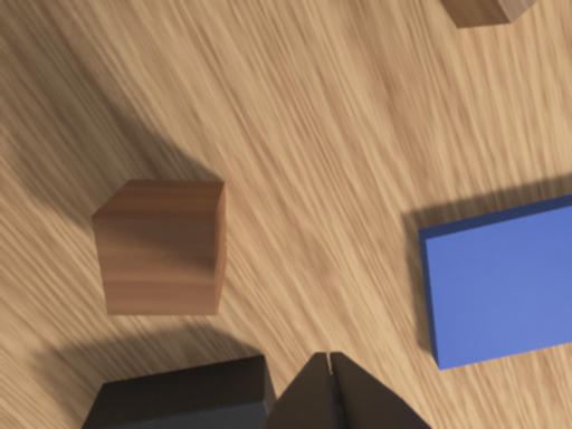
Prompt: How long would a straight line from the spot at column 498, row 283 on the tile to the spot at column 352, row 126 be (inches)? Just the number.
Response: 3.5

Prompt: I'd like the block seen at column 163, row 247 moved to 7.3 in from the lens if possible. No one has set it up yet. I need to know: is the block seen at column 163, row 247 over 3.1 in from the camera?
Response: yep

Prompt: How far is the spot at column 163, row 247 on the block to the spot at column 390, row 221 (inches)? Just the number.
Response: 3.5

